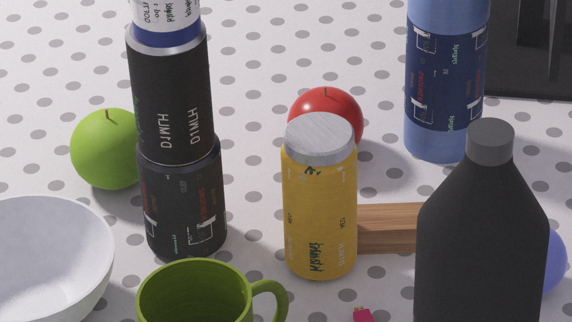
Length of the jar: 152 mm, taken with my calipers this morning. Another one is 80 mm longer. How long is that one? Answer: 232 mm
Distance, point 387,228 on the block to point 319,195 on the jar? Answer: roughly 104 mm
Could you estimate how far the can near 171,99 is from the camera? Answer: roughly 1105 mm
